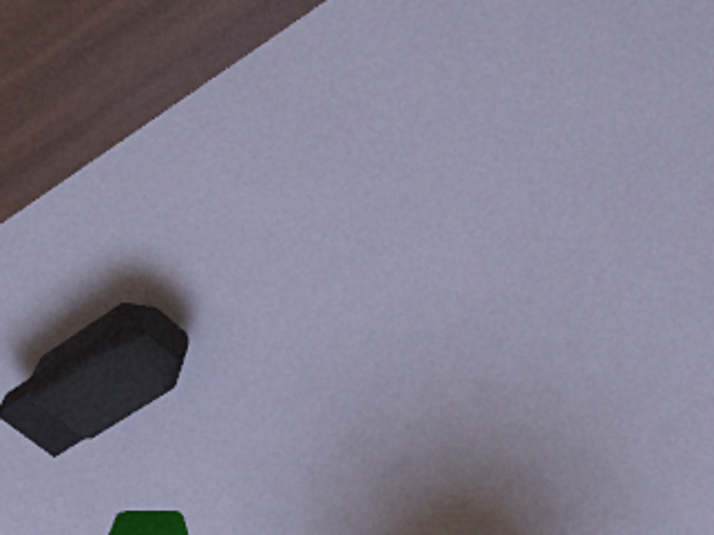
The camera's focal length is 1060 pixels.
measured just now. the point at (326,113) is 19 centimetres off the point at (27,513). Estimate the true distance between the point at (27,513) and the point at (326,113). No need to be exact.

19 centimetres

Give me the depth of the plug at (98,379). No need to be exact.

31 centimetres

